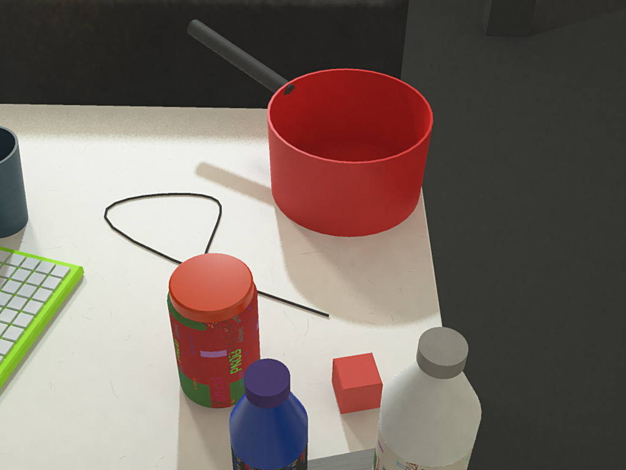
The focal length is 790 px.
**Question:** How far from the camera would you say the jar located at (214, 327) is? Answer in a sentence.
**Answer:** The jar located at (214, 327) sits about 69.3 centimeters away.

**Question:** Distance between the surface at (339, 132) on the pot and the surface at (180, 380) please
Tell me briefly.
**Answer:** Around 45.3 centimeters.

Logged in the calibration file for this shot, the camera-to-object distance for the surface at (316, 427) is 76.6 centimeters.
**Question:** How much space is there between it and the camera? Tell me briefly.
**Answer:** From what you told me, 76.6 centimeters.

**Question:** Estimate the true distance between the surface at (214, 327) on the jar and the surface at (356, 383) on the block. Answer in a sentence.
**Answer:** I get 15.5 centimeters.

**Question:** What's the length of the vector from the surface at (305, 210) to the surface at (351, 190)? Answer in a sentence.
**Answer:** I get 7.1 centimeters.

